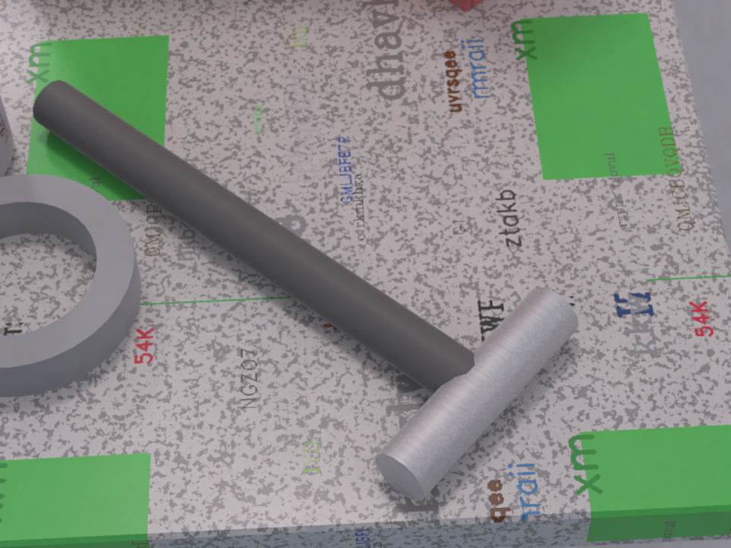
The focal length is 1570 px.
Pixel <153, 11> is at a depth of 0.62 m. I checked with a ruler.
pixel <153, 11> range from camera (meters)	0.62
